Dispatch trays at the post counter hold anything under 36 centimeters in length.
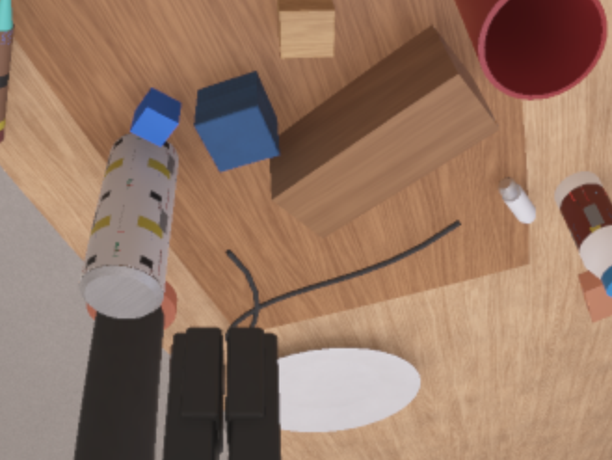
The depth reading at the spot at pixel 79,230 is 48.3 centimeters.
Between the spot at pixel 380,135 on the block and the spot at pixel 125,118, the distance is 18.3 centimeters.
